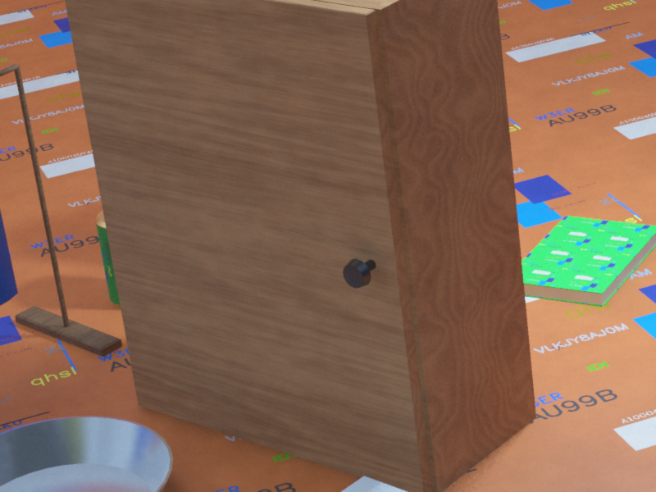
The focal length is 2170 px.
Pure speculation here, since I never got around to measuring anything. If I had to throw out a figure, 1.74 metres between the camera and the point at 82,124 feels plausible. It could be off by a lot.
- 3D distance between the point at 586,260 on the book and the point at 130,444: 0.6 metres
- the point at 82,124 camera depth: 3.13 metres
